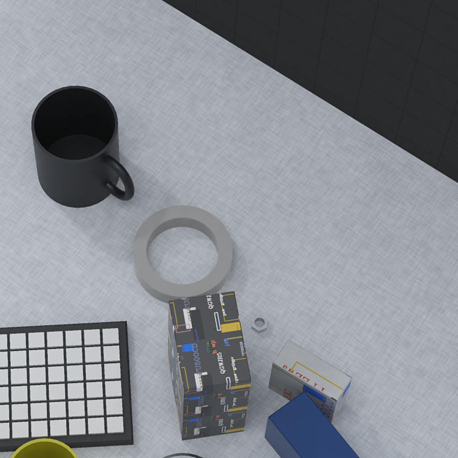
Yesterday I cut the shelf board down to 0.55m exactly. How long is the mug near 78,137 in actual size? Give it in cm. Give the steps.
Depth ≈ 188.3 cm
Edge pixels: (67, 86), (90, 205)
Size in pixels = √((90 − 67)² + (205 − 86)²) = 121 px
Focal length ≈ 1800 px
Real size = depth × size in pixels / focal length = 188.3 × 121 / 1800 = 12.7 cm
